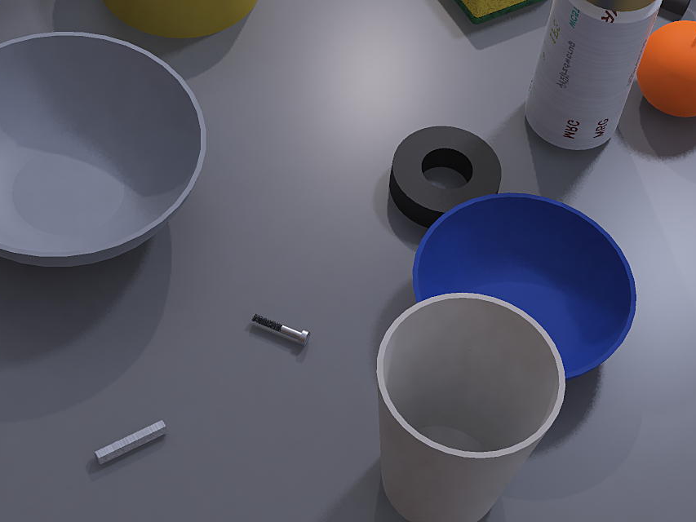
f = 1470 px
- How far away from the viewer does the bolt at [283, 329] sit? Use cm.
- approximately 84.1 cm
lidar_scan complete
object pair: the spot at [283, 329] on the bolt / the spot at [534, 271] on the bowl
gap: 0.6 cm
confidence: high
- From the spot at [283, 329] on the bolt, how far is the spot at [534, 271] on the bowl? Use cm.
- It looks closer to 15.8 cm, so I'd double-check that 0.6 cm.
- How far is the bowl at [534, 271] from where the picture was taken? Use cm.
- approximately 88.1 cm
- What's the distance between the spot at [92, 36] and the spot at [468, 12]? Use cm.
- approximately 26 cm
